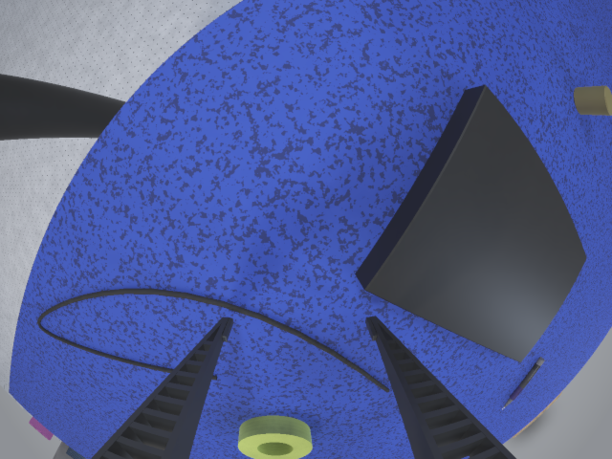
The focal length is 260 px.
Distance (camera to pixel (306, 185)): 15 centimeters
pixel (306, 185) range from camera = 15 centimeters
